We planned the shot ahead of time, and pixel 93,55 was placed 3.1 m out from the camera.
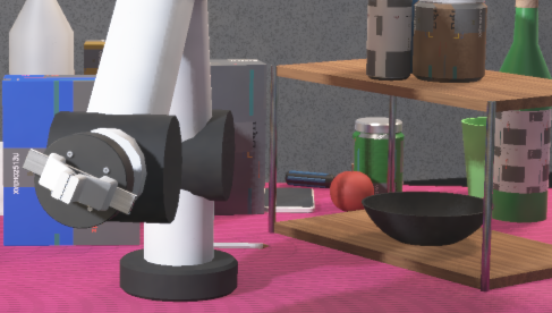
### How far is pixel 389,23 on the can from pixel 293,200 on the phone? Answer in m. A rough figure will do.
0.5 m

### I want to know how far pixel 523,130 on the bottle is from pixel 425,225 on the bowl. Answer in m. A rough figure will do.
0.4 m

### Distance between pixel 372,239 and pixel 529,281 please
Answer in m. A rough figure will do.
0.3 m

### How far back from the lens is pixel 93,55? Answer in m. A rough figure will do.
3.1 m

